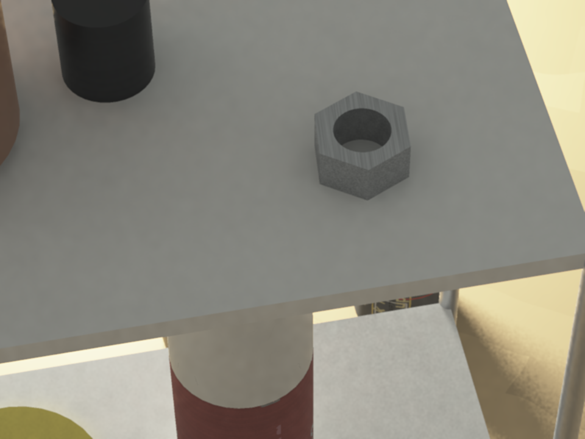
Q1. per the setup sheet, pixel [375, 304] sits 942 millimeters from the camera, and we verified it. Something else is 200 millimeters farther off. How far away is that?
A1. That comes to 1142 millimeters.

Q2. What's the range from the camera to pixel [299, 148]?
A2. That's 541 millimeters.

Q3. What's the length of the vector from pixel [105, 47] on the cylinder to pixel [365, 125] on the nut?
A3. Straight line: 72 millimeters.

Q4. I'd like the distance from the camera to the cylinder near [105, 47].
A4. It's 535 millimeters away.

